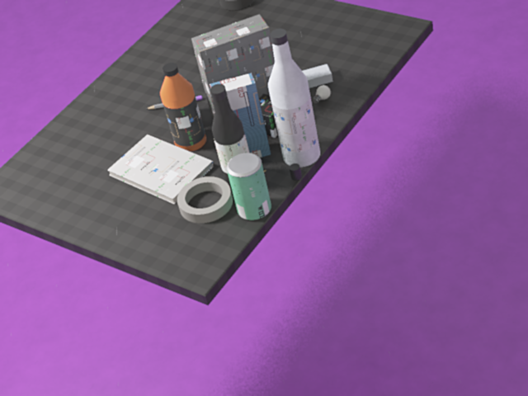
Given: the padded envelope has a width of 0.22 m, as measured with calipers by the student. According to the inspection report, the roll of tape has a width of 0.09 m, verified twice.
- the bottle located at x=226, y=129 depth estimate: 1.81 m
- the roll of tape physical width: 0.09 m
